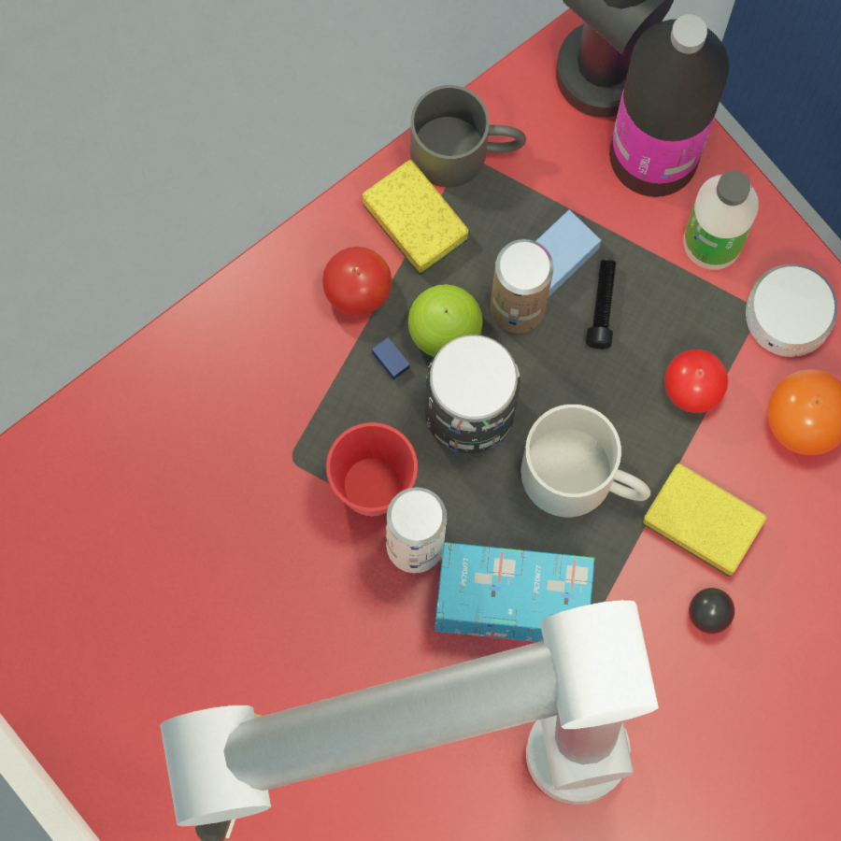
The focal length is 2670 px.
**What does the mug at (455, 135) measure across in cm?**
9 centimetres

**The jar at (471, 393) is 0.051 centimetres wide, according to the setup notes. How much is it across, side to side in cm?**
That 0.051 centimetres doesn't fit this picture. I'd estimate 8 centimetres.

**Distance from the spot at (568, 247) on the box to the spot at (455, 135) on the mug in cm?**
16 centimetres

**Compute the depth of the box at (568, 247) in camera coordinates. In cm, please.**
254 centimetres

